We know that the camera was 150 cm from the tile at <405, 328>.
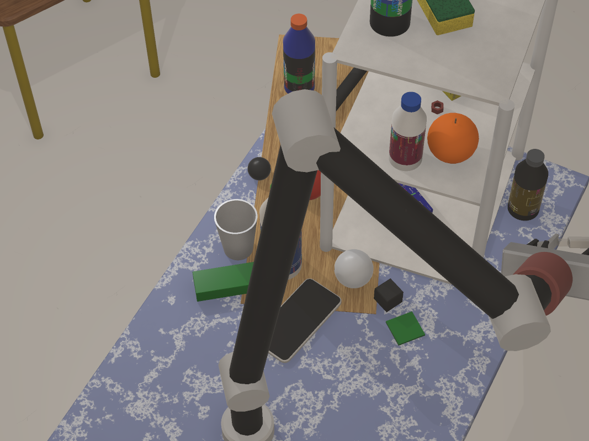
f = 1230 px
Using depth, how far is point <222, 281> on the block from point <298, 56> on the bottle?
34 cm
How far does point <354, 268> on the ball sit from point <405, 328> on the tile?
10 cm
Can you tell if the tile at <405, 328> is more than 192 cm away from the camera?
No
